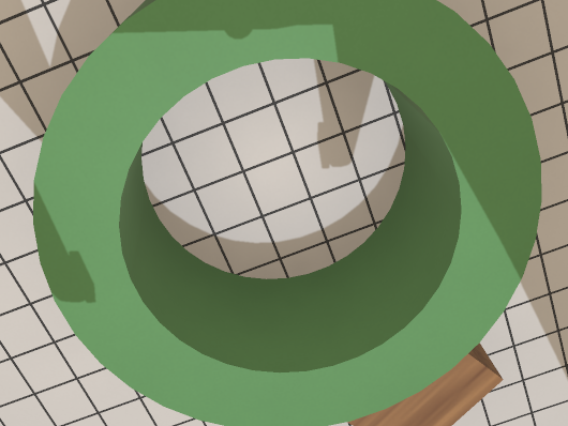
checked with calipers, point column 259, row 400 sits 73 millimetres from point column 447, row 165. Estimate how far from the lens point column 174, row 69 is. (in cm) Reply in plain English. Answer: The distance from the camera to point column 174, row 69 is 13.2 cm.
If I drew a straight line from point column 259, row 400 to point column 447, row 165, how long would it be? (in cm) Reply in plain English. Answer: The vector from point column 259, row 400 to point column 447, row 165 has a length of 7.3 cm.
